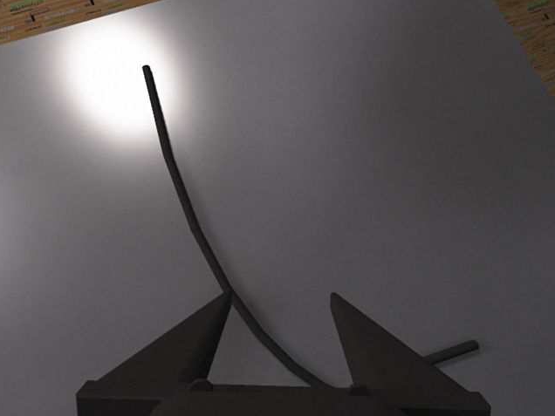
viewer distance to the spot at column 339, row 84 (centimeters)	30.9
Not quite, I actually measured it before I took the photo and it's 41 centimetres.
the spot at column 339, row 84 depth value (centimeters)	41
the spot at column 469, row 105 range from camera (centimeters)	42.4
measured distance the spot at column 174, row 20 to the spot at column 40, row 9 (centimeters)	173.7
